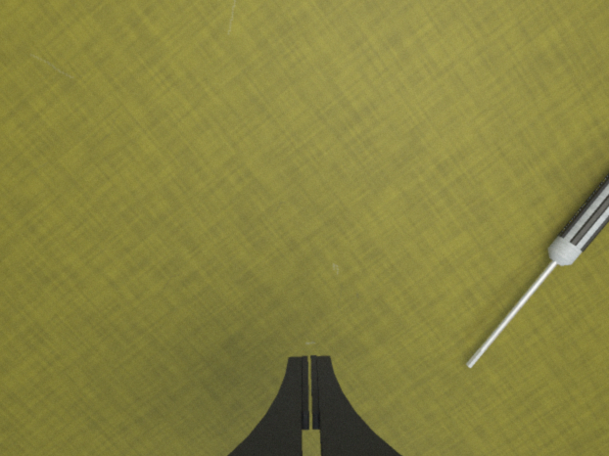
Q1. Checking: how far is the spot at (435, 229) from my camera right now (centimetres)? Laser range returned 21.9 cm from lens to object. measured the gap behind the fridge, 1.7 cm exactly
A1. 21.9 cm

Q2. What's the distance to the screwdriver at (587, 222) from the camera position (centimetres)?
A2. 20.6 cm

